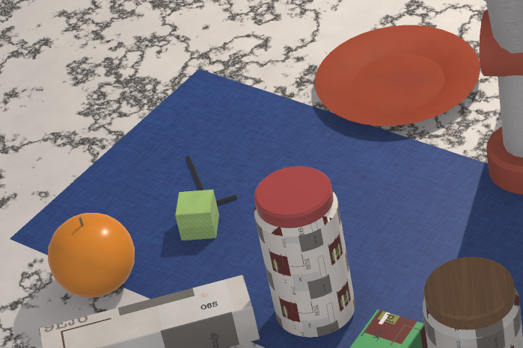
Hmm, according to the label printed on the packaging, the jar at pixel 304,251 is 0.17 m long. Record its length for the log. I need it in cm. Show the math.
Real size = 17.0 cm (given)
Answer: 17.0 cm
